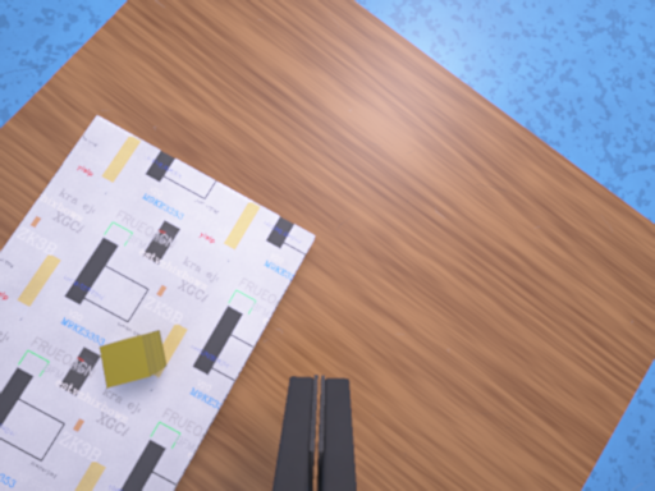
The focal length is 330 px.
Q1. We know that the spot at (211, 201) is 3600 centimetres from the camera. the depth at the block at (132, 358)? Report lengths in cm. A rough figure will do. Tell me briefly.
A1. Close to 14 centimetres.

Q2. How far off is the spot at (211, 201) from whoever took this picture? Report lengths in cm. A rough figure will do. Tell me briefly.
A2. I think there's been a mix-up: it looks like 17 centimetres, not 3600 centimetres.

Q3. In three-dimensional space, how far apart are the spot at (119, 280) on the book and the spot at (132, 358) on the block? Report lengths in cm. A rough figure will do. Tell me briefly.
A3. 4 centimetres or so.

